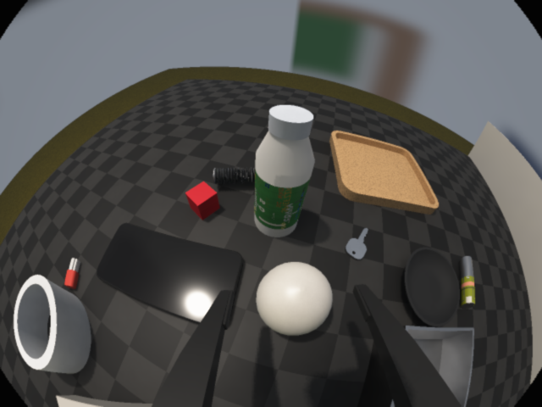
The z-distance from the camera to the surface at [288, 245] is 19.4 cm.
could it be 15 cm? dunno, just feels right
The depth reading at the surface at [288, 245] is 19.4 cm.
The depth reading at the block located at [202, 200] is 19.1 cm.
